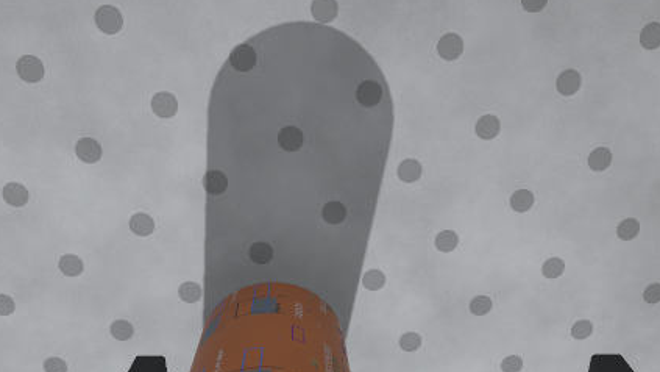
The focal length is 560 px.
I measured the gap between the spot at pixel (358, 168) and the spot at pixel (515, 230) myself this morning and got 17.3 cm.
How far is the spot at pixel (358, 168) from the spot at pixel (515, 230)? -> 17.3 cm
